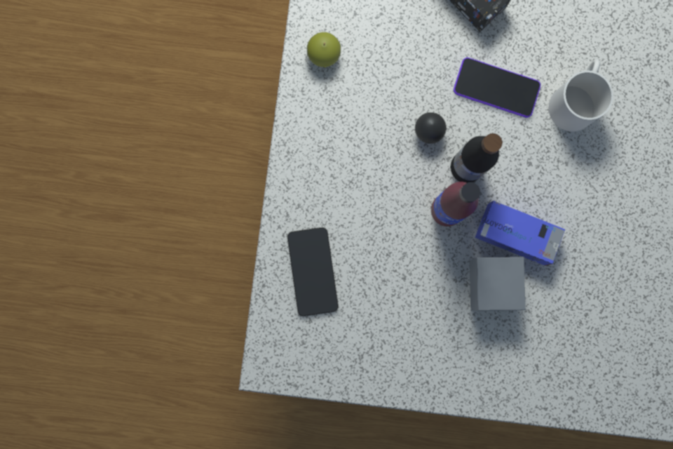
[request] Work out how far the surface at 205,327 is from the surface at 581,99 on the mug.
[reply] 3.6 ft
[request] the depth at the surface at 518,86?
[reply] 5.6 ft
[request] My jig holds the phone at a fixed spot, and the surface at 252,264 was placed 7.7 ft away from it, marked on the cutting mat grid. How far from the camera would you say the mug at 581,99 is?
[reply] 5.6 ft
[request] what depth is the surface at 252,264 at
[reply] 7.7 ft
